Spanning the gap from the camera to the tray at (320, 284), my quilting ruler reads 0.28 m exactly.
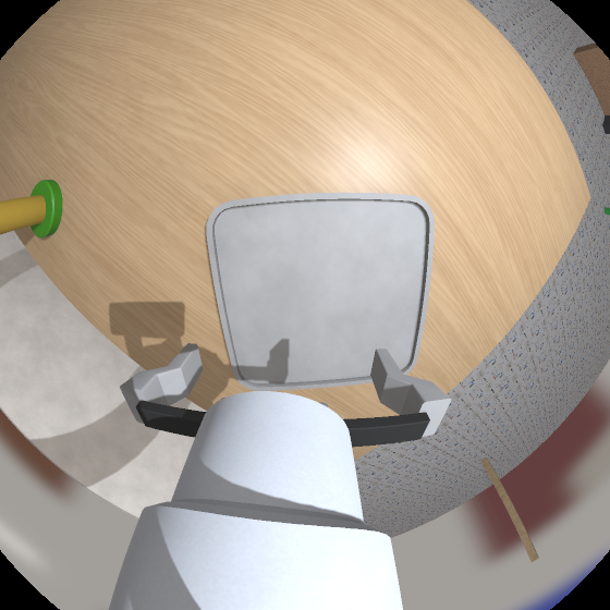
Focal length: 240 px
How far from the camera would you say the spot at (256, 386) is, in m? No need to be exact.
0.33 m
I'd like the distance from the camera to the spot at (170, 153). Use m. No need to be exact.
0.21 m
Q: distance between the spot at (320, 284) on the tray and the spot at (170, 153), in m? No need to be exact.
0.24 m
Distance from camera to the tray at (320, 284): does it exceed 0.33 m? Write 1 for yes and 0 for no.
0
